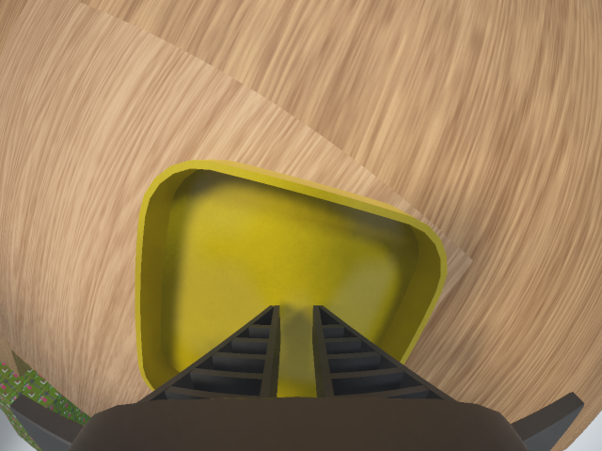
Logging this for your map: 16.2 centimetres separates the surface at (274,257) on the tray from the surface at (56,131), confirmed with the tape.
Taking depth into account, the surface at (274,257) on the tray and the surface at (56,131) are 16.2 centimetres apart.
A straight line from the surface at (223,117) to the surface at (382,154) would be 7.8 centimetres long.
